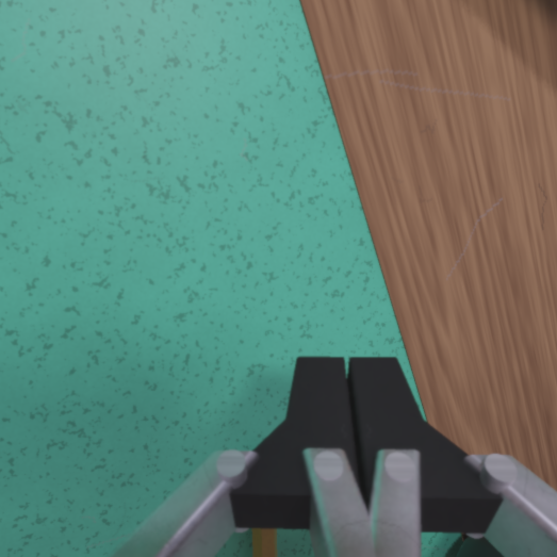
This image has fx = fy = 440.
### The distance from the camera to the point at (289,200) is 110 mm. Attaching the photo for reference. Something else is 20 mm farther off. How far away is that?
Going by the figure you gave, it's 130 mm.

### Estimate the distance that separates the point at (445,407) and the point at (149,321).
98 mm

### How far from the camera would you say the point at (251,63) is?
The camera is 100 mm from the point at (251,63).

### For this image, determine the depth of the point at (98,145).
The depth is 93 mm.

